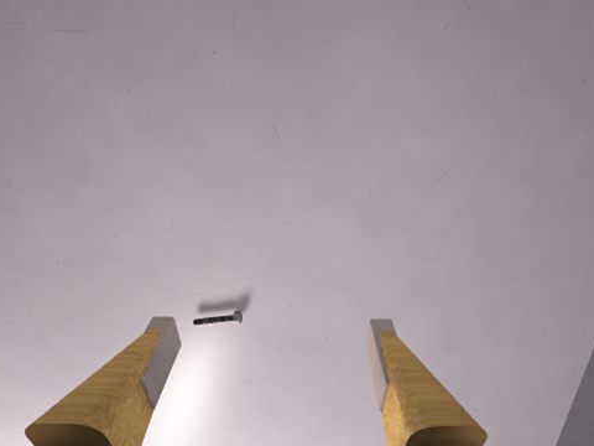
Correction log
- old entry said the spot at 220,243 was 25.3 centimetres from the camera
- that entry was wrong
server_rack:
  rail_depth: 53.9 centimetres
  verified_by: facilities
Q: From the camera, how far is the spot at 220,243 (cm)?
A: about 20.8 centimetres
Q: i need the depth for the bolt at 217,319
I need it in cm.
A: about 23.7 centimetres
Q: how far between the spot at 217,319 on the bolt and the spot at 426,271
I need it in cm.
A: about 16.4 centimetres
